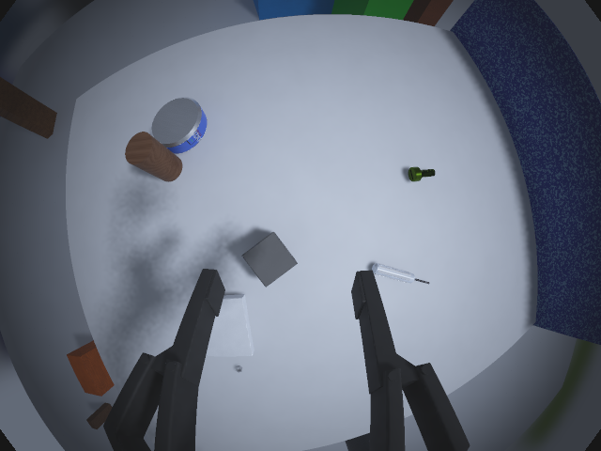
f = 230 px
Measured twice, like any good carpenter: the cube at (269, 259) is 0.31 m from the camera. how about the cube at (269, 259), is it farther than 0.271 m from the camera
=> yes
